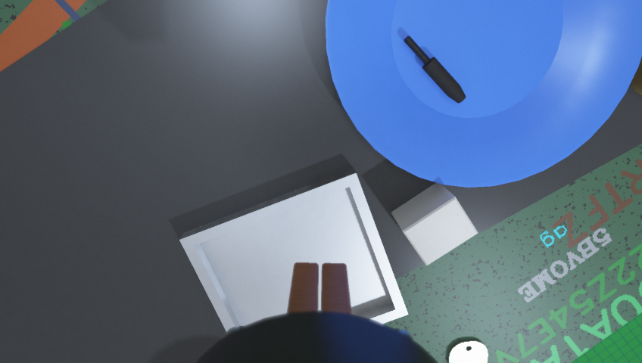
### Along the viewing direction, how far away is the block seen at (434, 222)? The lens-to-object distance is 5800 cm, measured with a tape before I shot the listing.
5800 cm can't be right. It looks like about 23.6 cm.

